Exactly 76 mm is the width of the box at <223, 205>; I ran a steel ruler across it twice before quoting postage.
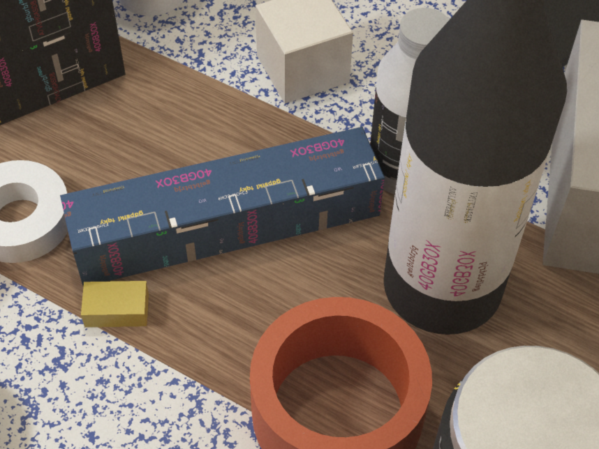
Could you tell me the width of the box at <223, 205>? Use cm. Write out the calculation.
Actual size: about 7.6 cm (given)
No estimate is needed, so the answer is 7.6 cm.
